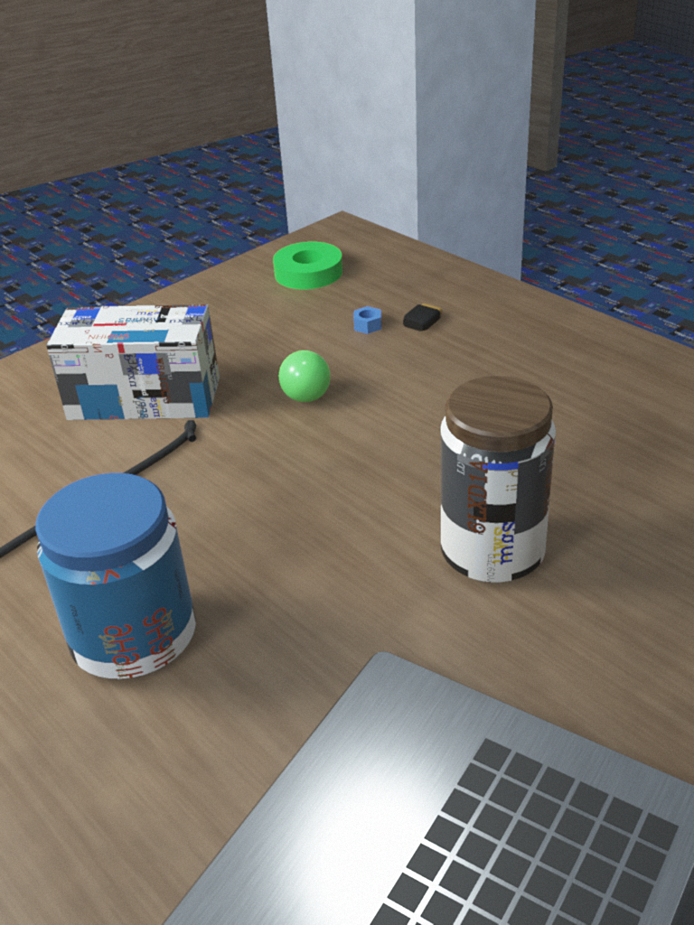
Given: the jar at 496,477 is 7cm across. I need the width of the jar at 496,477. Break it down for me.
True span ≈ 7.0 cm (as stated)
No estimate is needed, so the answer is 7.0 cm.
